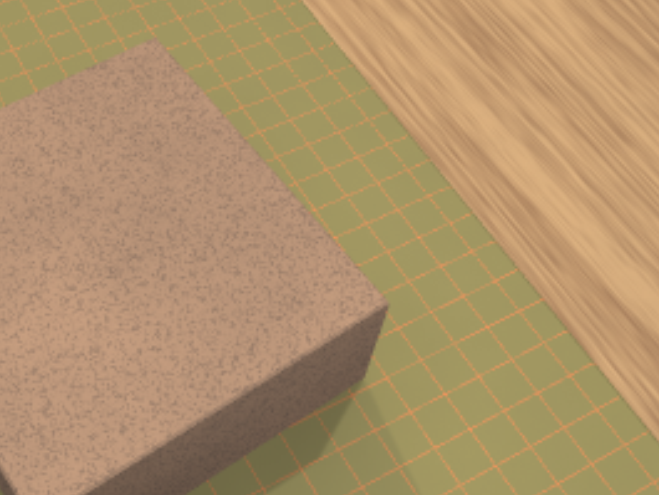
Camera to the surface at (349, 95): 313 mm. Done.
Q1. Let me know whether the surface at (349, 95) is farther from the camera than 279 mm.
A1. Yes

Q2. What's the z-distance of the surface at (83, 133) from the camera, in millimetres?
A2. Approx. 244 mm

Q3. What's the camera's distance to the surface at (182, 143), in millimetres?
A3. Approx. 246 mm

